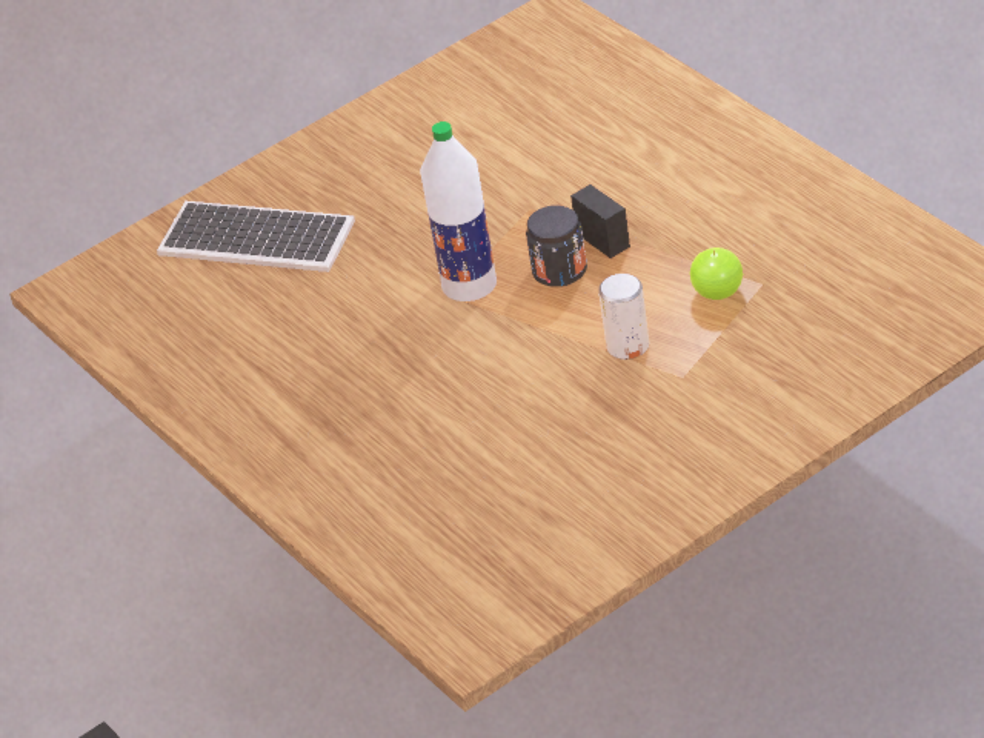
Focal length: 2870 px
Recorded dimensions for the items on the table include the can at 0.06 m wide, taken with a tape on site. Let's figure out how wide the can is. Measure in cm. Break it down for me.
Real size ≈ 6.0 cm (as stated)
No estimate is needed, so the answer is 6.0 cm.
